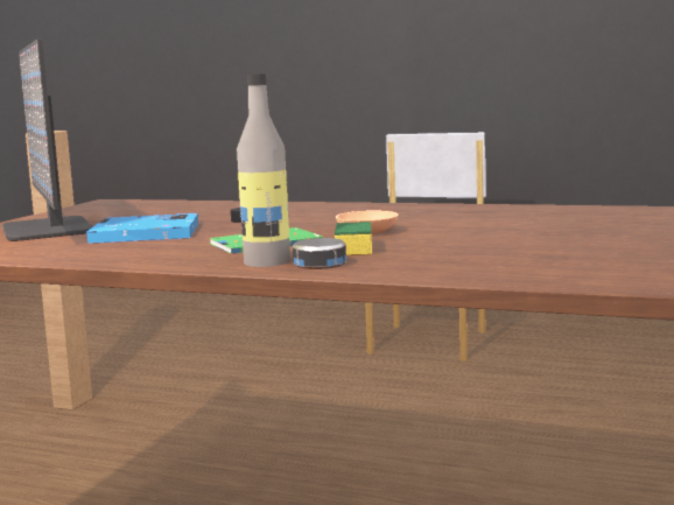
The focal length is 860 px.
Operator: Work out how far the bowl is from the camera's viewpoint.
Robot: 1.58 metres.
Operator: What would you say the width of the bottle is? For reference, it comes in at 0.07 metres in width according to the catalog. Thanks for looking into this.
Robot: 0.07 metres.
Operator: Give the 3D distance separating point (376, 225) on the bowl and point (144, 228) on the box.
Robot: 0.43 metres.
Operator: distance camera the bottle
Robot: 1.29 metres.
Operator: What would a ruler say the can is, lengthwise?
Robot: 0.08 metres.
